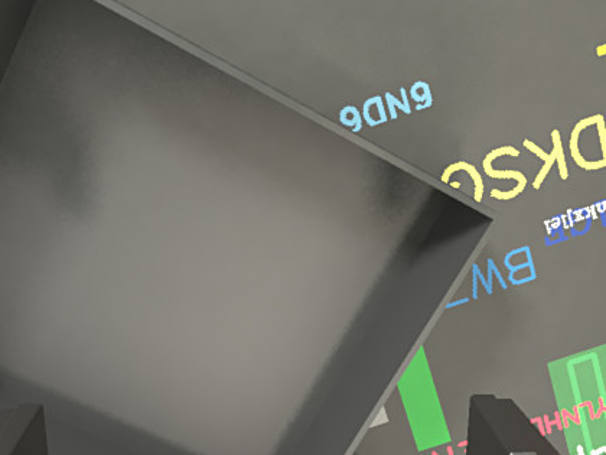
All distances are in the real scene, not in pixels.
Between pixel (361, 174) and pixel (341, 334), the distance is 7 centimeters.
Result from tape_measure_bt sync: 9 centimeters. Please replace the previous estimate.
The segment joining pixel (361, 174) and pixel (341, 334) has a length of 9 centimeters.
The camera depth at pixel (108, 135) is 32 centimeters.
